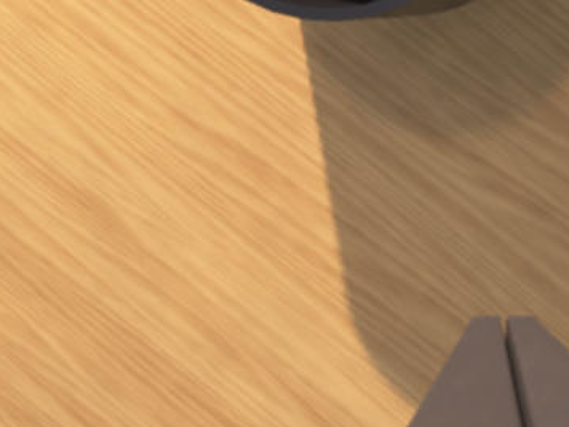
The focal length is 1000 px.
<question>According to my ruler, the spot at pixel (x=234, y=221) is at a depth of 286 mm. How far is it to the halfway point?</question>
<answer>That comes to 143 mm.</answer>
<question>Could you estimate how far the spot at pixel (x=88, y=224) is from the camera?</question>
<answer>That's 301 mm.</answer>
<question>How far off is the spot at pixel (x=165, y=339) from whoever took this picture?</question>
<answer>That's 301 mm.</answer>
